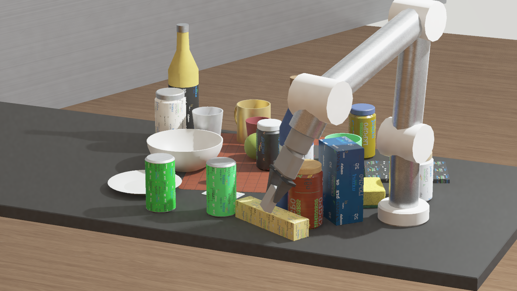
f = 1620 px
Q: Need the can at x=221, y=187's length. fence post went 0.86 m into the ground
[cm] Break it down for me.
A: Depth ≈ 356.1 cm
Opposite edges: (221, 157), (221, 217)
Size in pixels = 217 − 157 = 60 px
Physical size = depth × size in pixels / focal length = 356.1 × 60 / 1620 = 13.2 cm
